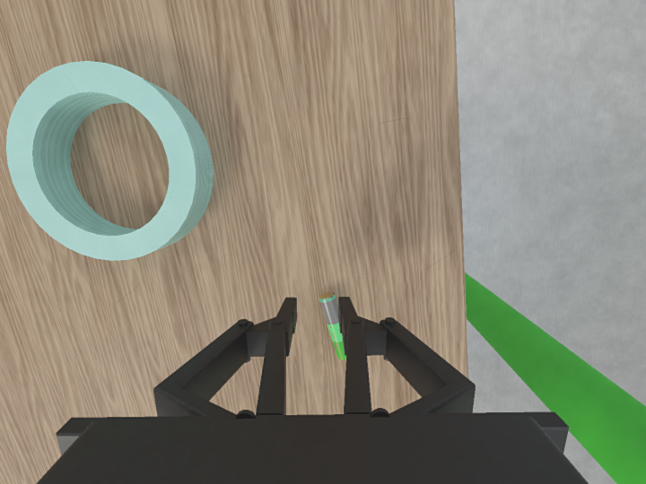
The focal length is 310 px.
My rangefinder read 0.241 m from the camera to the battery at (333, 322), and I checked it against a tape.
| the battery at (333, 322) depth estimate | 0.241 m |
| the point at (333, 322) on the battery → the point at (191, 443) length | 0.165 m |
